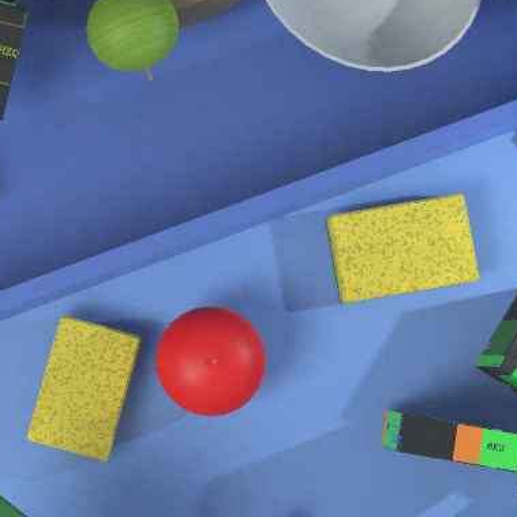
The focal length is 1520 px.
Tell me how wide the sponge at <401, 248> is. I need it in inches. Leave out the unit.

2.5

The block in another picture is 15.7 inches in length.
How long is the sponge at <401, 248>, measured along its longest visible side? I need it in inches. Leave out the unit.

4.1

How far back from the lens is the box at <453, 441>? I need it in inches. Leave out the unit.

41.4

